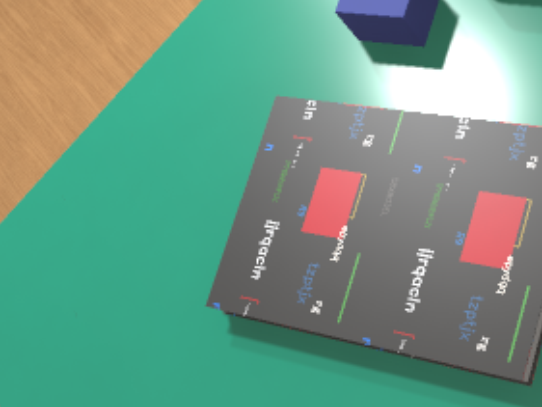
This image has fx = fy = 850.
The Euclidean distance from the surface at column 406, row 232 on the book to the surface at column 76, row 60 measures 139 cm.
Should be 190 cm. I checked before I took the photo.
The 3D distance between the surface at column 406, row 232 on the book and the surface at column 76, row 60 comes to 190 cm.
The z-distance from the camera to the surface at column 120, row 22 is 235 cm.
